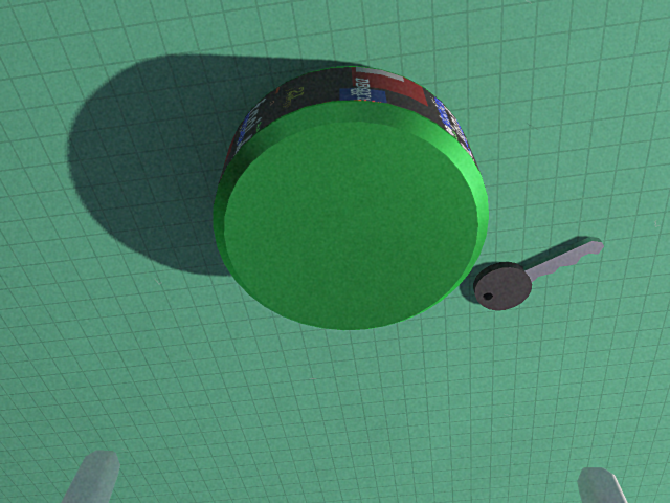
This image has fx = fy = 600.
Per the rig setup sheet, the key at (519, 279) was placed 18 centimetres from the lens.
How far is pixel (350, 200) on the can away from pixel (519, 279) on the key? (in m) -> 0.072m.
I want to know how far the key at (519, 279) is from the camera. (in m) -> 0.18m.
